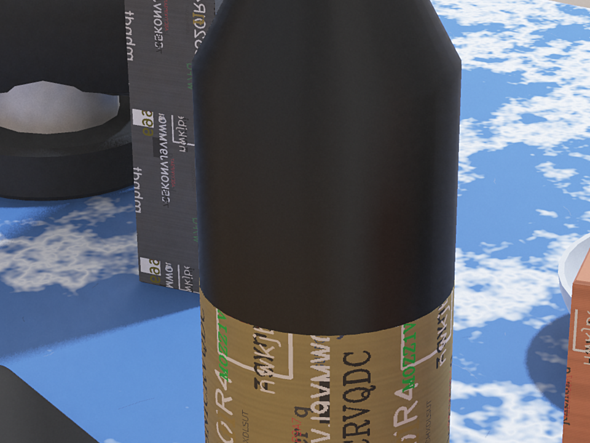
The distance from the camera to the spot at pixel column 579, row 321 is 433 mm.
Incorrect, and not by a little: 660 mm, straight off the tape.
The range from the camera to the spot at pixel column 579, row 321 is 660 mm.
